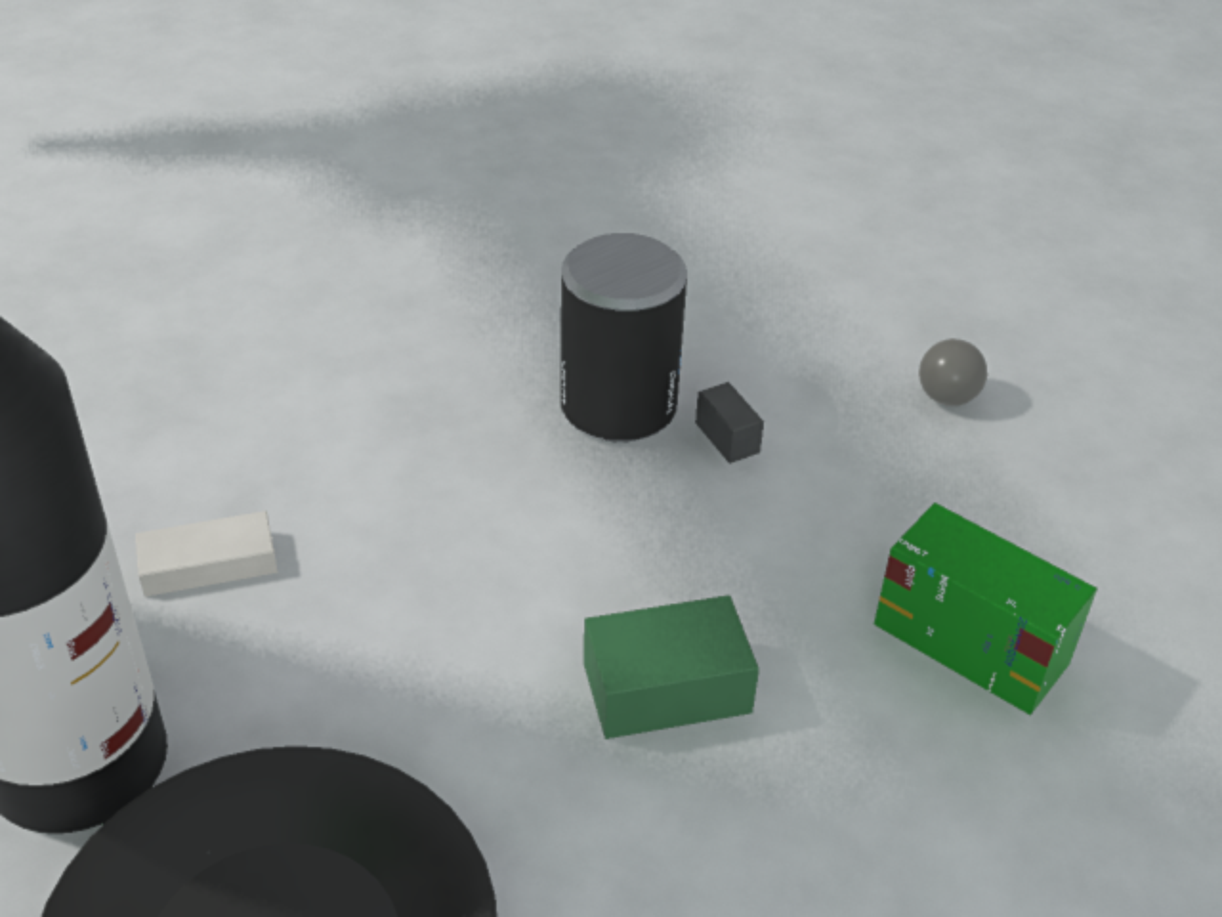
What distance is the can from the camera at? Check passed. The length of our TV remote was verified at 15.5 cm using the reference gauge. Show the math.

Physical size ≈ 12.5 cm
Opposite edges: (621, 440), (625, 234)
Apparent size = sqrt((625 - 621)^2 + (440 - 234)^2) = 206 px
Focal length ≈ 1520 px
Distance from the camera = focal length * physical size / apparent size = 1520 * 12.5 / 206 = 92.2 cm
